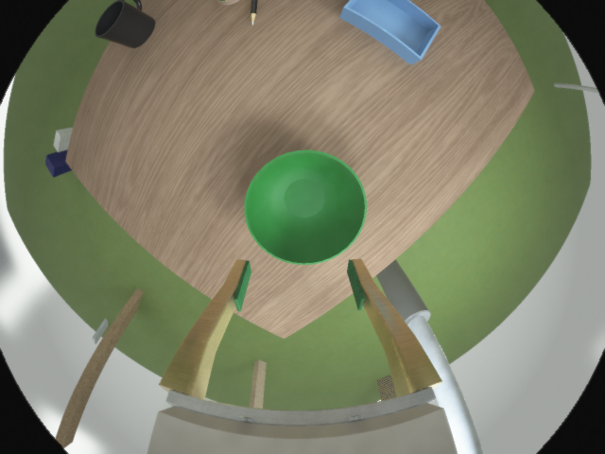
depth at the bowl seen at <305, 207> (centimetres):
31
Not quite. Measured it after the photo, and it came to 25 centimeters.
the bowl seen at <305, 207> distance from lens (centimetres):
25
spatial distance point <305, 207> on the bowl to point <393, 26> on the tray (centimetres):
27
